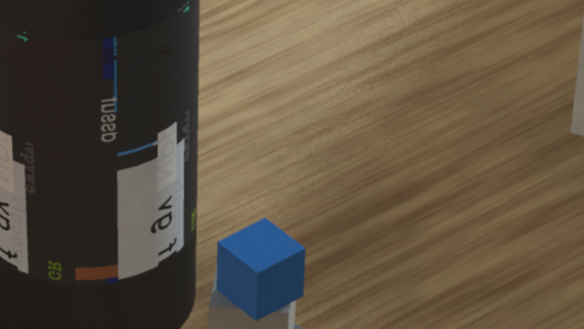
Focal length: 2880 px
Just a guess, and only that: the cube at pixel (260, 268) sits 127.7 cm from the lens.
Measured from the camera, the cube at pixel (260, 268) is 100.5 cm away.
